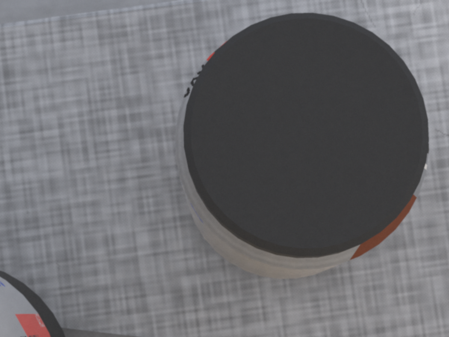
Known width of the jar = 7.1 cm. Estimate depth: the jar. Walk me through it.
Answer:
Physical size ≈ 7.1 cm (from the question)
Edges: (183, 189), (421, 94)
Size in the image = sqrt((421 - 183)^2 + (189 - 94)^2) = 256 px
Focal length ≈ 1310 px
Depth = focal length * physical size / size in the image = 1310 * 7.1 / 256 = 36.3 cm
